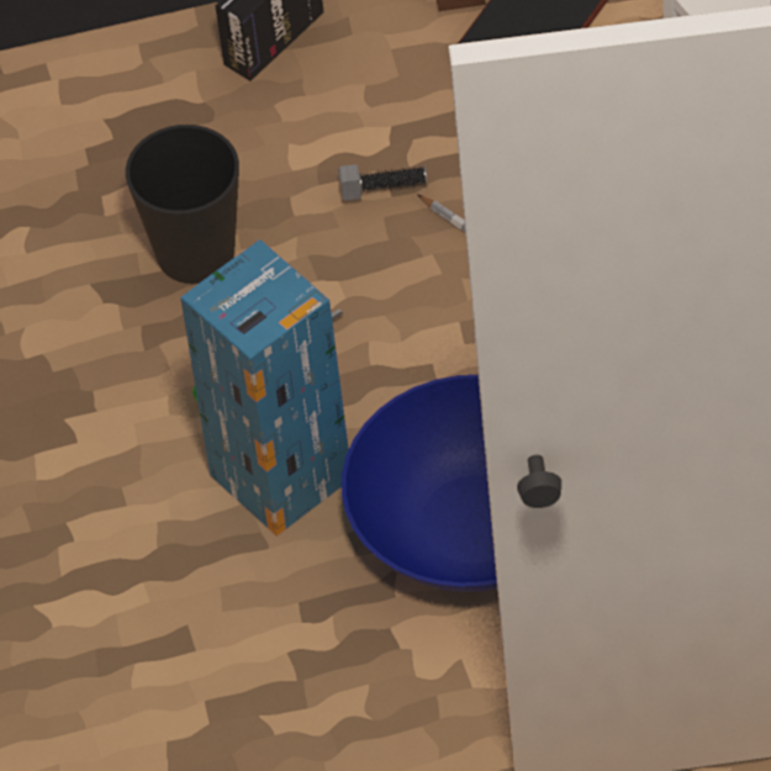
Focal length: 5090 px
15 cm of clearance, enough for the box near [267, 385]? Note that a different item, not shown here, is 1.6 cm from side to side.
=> Yep.
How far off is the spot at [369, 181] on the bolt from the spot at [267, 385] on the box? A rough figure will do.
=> Roughly 33 cm.
